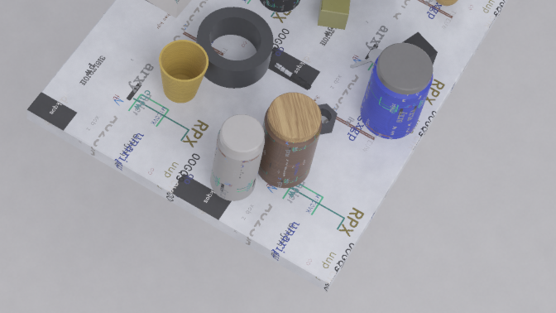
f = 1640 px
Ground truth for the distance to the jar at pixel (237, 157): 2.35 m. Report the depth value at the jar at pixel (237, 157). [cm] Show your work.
Distance = 235.0 cm (your figure)
There's nothing to calculate: the depth is 235.0 cm.
